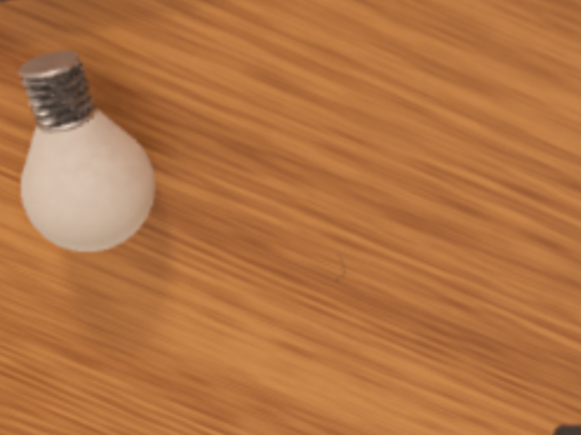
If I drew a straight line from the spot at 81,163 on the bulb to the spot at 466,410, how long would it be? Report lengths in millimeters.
About 106 mm
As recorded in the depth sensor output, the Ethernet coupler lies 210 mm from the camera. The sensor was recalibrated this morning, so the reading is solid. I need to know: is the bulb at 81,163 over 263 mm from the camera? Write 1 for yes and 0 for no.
0
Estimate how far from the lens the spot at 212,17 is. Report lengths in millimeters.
About 186 mm
